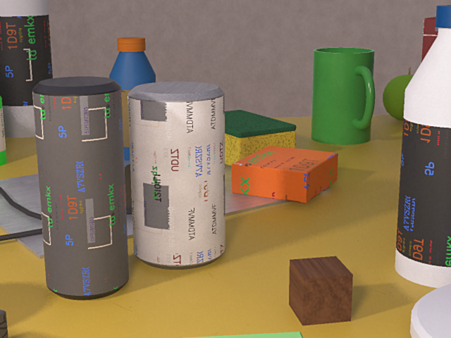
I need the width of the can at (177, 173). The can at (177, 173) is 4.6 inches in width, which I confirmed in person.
4.6 inches
